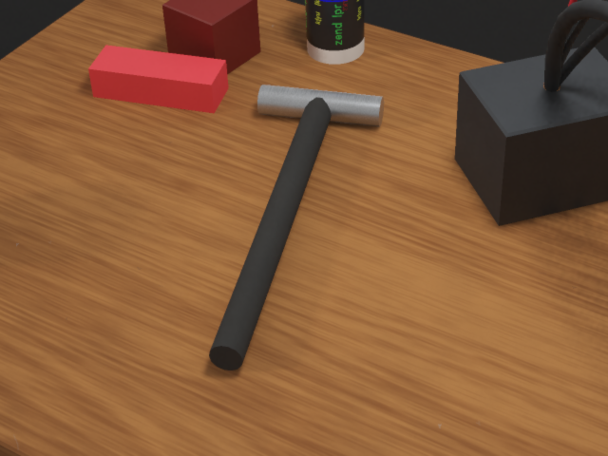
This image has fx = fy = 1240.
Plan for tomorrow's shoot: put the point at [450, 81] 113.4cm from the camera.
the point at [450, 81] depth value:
115.2cm
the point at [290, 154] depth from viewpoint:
103.6cm
